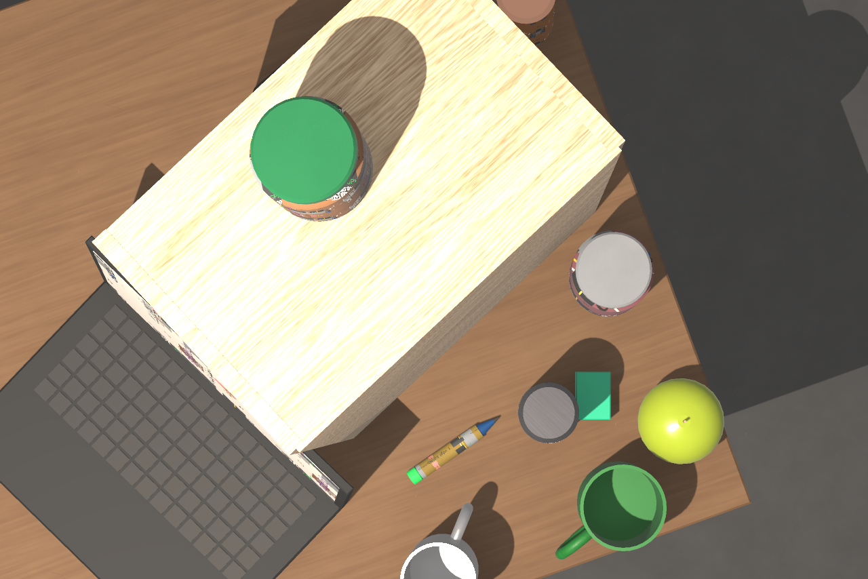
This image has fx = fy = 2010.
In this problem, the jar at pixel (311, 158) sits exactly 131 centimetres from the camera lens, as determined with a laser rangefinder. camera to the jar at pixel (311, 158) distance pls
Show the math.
Depth ≈ 131.0 cm, as given
No estimate is needed, so the answer is 131.0 cm.
